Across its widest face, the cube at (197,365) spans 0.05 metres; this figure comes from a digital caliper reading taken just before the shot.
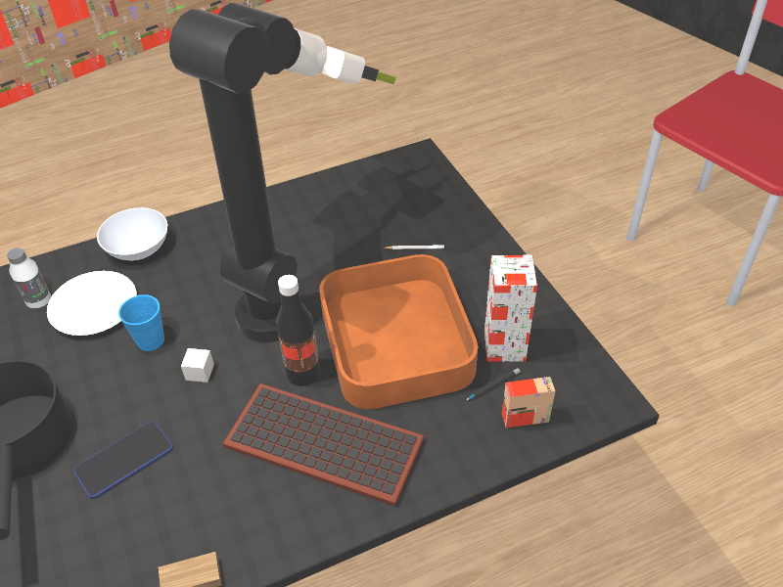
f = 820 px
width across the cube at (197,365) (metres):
0.05
